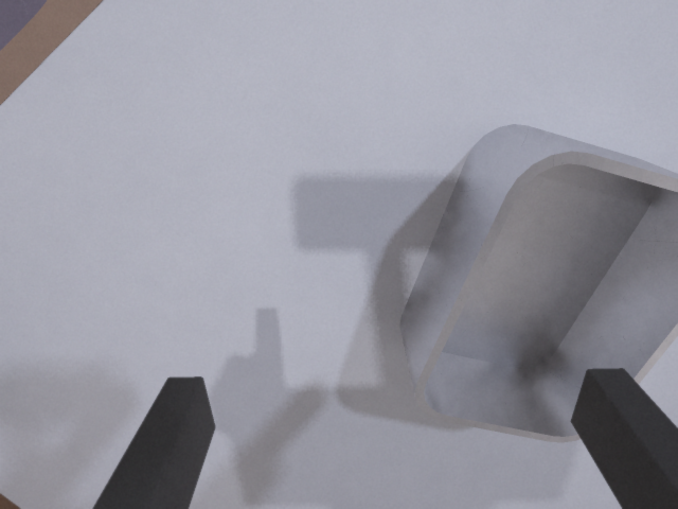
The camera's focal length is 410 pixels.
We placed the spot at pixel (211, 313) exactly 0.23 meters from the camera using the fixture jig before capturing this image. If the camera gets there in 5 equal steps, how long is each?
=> 0.046 meters
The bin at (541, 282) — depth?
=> 0.218 meters
